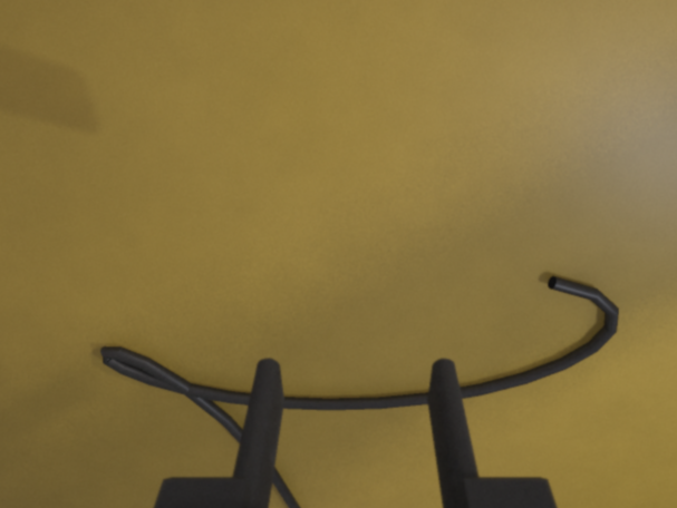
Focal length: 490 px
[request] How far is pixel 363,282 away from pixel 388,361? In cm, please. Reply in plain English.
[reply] ~5.9 cm
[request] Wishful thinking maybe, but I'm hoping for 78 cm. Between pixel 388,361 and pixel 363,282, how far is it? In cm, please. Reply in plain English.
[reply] The distance is about 5.9 cm.
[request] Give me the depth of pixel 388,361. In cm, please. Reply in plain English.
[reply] The depth is 27.3 cm.
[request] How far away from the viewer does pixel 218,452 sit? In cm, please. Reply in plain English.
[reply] About 32 cm from the camera.
